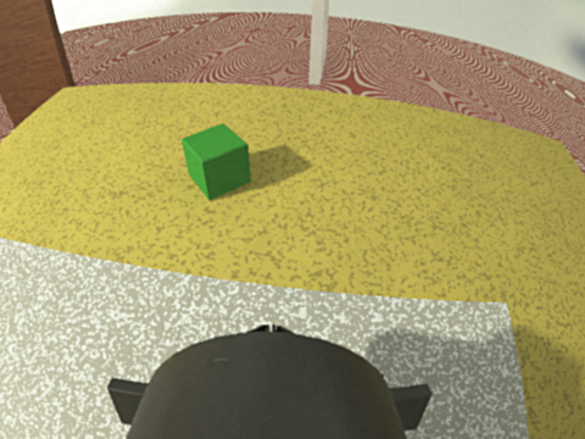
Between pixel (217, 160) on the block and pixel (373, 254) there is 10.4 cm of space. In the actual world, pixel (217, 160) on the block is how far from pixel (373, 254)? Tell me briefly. It's 10.4 cm.
